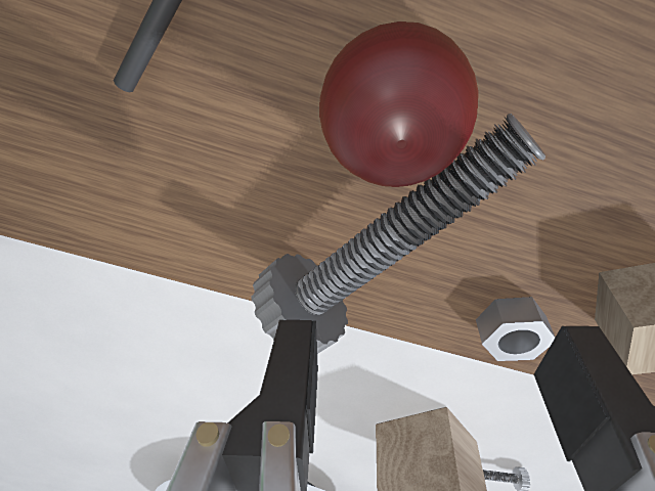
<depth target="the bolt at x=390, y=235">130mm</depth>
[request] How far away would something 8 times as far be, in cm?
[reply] 104 centimeters
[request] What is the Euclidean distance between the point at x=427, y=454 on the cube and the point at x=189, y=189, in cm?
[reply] 18.7 centimeters
